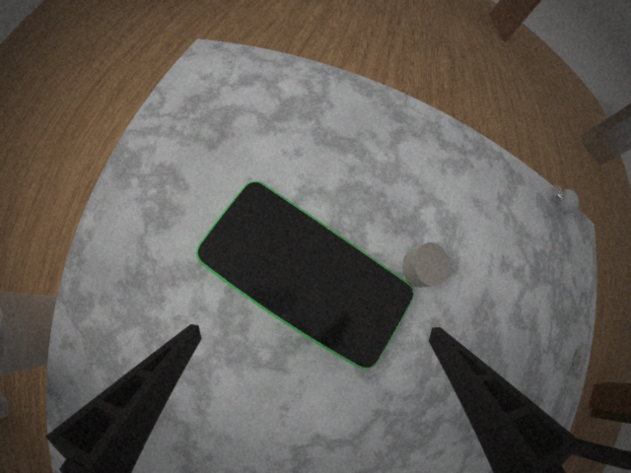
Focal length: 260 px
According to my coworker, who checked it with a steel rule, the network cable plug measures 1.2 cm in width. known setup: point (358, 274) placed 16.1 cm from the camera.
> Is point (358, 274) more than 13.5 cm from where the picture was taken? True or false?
true
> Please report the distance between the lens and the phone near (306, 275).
15.6 cm
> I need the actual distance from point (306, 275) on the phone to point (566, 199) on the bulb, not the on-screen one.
31.8 cm
